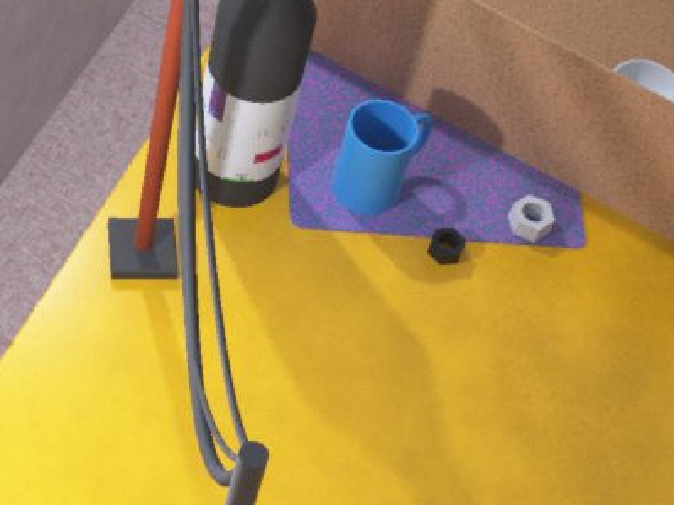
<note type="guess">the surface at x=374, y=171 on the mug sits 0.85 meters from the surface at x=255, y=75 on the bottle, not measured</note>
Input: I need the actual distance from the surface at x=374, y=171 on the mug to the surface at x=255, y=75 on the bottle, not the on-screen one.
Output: 0.18 meters.
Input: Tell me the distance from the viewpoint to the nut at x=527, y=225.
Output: 1.85 meters.
